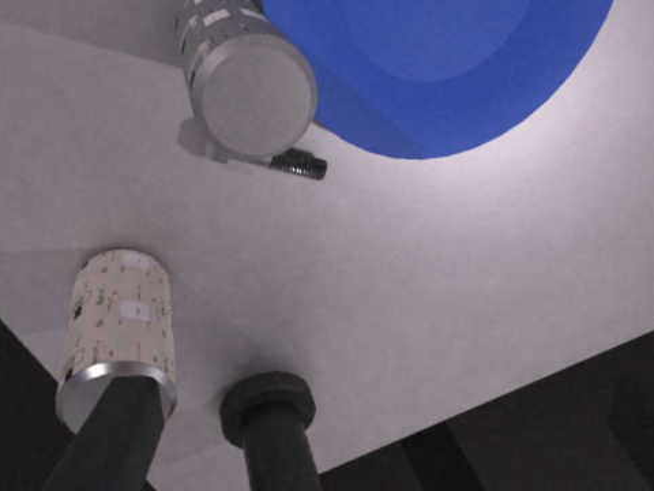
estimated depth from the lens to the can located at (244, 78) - 21.4 cm
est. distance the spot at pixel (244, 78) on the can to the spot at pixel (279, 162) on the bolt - 15.2 cm
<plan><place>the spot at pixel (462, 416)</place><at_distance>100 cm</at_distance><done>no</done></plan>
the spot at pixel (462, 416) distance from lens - 227.4 cm
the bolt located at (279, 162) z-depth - 36.5 cm
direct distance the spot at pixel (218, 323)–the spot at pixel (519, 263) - 28.3 cm
